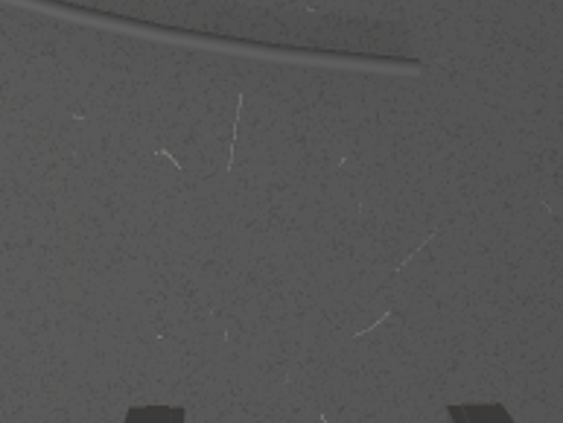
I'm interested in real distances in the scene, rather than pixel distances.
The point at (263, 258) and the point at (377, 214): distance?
1.7 inches.
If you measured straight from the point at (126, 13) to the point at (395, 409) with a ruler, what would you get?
7 inches.
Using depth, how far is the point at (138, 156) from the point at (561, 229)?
6 inches.
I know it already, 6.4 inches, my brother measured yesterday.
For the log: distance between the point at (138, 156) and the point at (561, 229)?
6.4 inches.
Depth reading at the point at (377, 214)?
14.4 inches.
